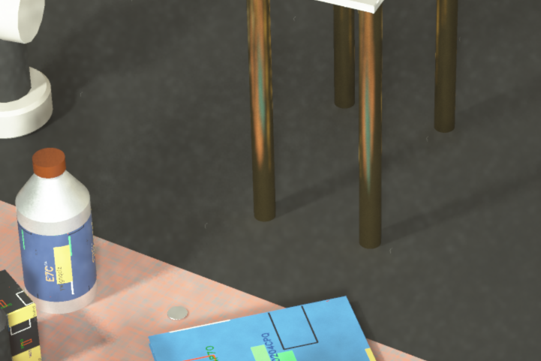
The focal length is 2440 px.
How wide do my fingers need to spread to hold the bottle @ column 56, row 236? 0.07 metres or so.
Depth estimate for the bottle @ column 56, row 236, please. It's 2.27 metres away.
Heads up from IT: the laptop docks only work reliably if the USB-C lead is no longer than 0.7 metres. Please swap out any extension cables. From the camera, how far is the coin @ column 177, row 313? It's 2.33 metres away.
